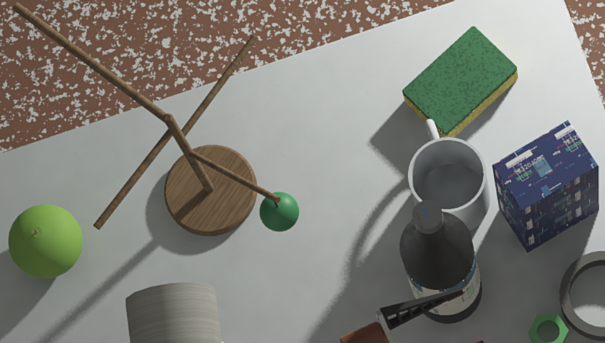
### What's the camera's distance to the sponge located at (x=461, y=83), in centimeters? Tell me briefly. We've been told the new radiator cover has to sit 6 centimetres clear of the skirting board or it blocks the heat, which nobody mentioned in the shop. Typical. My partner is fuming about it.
The sponge located at (x=461, y=83) sits 244 centimetres from the camera.

